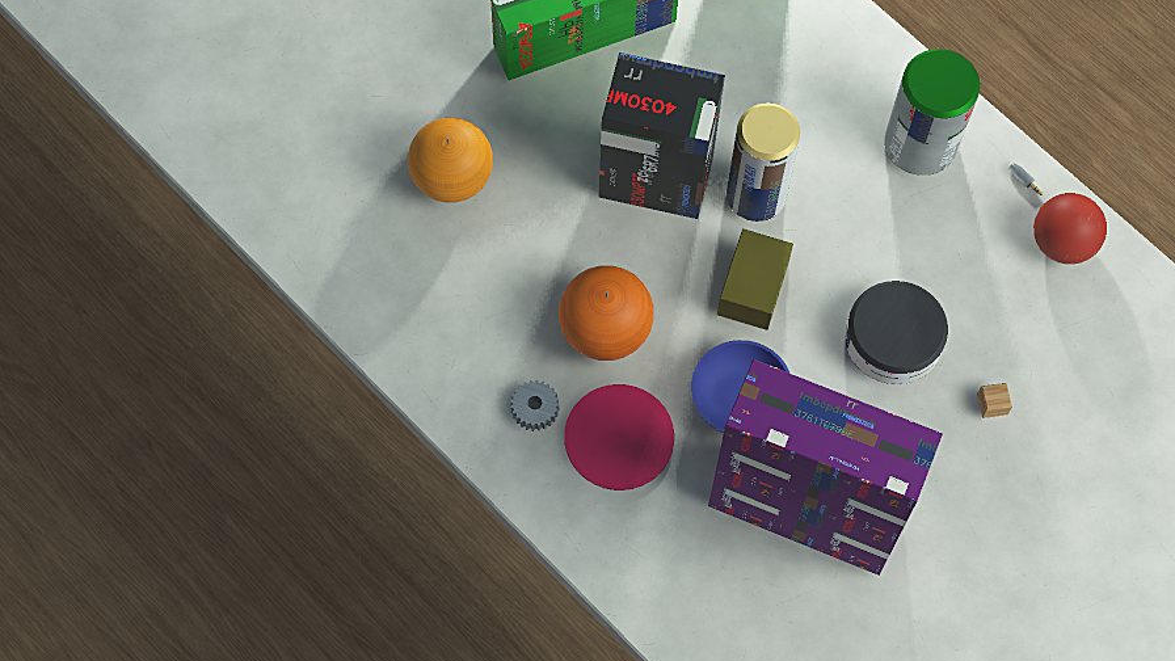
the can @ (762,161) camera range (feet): 6.1
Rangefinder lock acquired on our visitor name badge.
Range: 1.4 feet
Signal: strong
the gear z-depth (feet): 6.2
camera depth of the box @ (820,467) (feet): 5.5
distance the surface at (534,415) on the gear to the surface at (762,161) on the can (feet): 0.9
